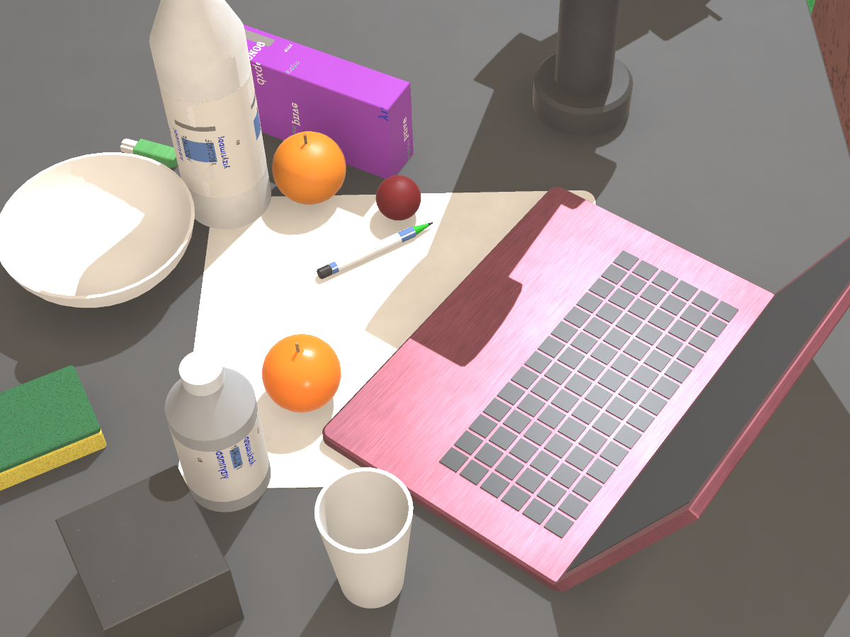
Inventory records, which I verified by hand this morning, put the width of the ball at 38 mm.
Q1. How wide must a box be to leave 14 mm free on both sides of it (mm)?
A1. 66 mm

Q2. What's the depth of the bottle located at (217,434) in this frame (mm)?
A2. about 922 mm

